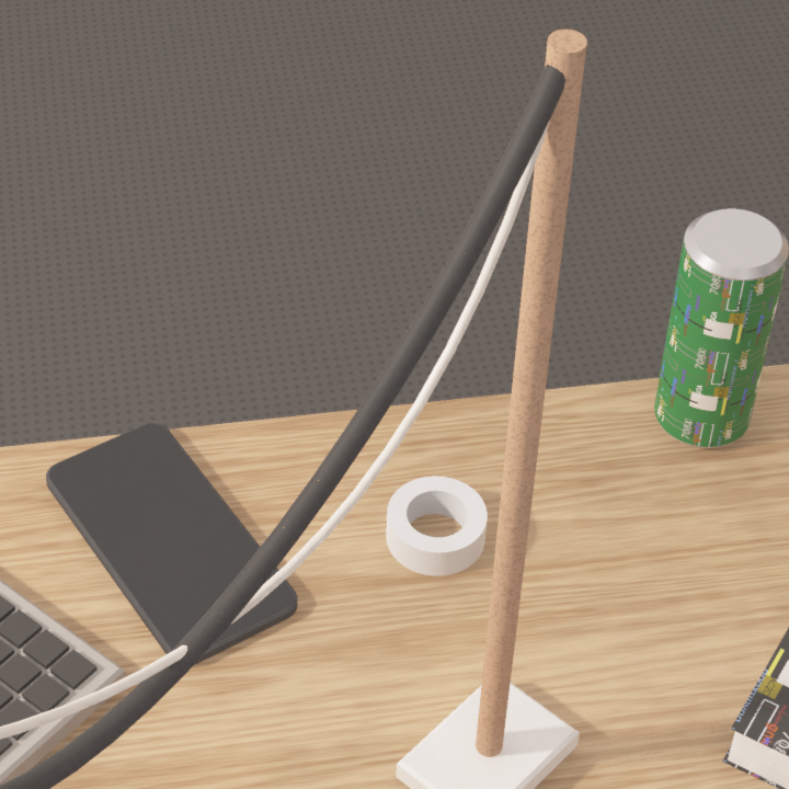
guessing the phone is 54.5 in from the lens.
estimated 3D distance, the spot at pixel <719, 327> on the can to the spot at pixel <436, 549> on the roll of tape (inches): 7.3
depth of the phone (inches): 41.7
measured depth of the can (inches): 41.2
